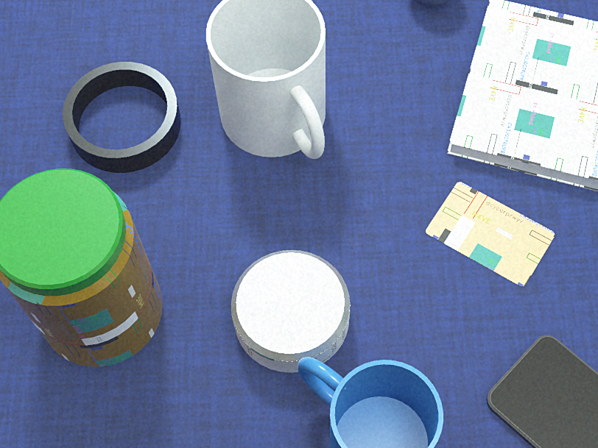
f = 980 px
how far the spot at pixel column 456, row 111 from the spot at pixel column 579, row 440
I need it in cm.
~28.2 centimeters
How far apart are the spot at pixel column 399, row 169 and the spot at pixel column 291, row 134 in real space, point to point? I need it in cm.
~9.2 centimeters
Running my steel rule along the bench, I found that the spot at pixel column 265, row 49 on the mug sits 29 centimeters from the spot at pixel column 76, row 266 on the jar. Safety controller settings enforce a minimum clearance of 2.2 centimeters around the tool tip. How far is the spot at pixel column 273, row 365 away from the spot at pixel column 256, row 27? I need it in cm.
~26.9 centimeters
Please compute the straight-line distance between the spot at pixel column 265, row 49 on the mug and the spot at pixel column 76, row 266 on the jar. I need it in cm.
29 centimeters
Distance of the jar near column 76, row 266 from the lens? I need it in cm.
~59.8 centimeters
